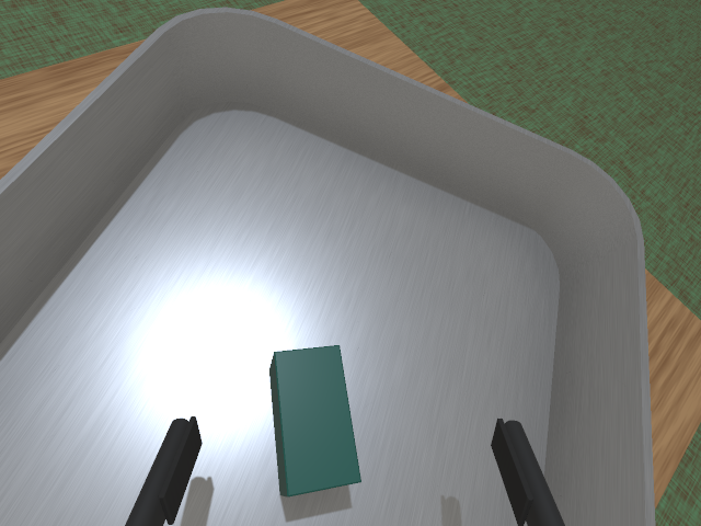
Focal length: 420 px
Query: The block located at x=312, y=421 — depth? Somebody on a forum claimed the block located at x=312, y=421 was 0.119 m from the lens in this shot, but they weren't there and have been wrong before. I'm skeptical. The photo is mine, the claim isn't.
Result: 0.158 m.
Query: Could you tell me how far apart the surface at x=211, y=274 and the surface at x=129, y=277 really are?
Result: 0.037 m.
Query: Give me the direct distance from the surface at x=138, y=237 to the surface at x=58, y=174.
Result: 0.048 m.
